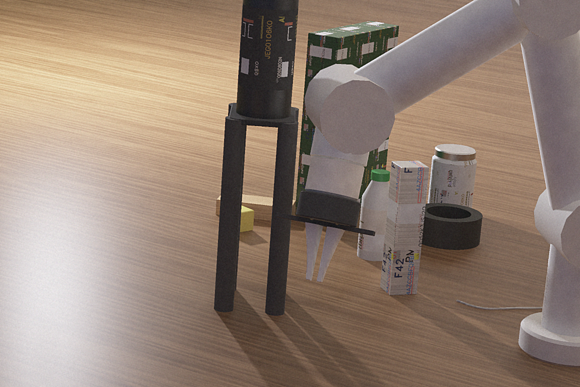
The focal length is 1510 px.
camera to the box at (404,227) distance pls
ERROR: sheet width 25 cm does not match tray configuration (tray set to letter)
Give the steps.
Real span ≈ 20.3 cm
Opposite edges: (397, 295), (410, 161)
Span in pixels = √((410 − 397)² + (295 − 161)²) = 135 px
Depth = focal length × real span ÷ span in pixels = 1510 × 20.3 ÷ 135 = 227.1 cm
